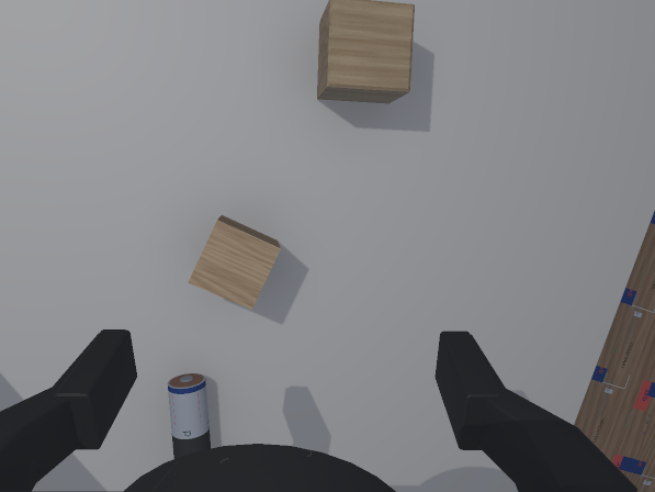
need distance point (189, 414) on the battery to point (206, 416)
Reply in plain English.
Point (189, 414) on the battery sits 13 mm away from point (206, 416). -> Straight-line distance, point (189, 414) on the battery to point (206, 416): 13 mm.
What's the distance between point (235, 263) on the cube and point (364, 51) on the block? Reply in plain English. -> Taking depth into account, point (235, 263) on the cube and point (364, 51) on the block are 128 mm apart.
